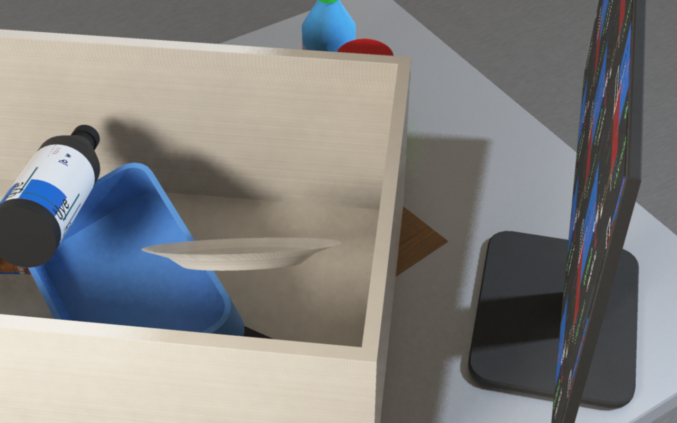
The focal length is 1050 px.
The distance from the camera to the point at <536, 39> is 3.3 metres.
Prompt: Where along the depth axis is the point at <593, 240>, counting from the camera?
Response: The depth is 0.94 metres.

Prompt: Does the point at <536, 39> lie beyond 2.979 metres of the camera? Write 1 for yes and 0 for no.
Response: 1

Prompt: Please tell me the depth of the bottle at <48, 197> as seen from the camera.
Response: The depth is 1.204 metres.

